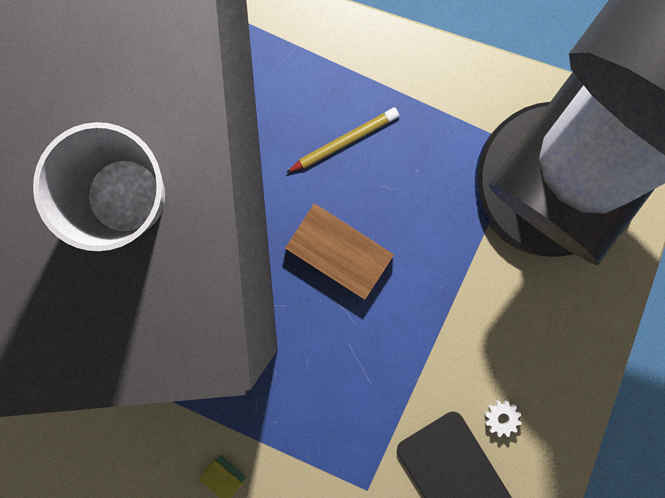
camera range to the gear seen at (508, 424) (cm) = 137.2
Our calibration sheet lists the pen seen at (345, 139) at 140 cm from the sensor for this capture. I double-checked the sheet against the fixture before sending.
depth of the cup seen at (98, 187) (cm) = 93.9
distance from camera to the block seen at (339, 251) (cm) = 138.1
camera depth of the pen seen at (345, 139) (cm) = 140
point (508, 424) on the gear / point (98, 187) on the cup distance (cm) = 58.4
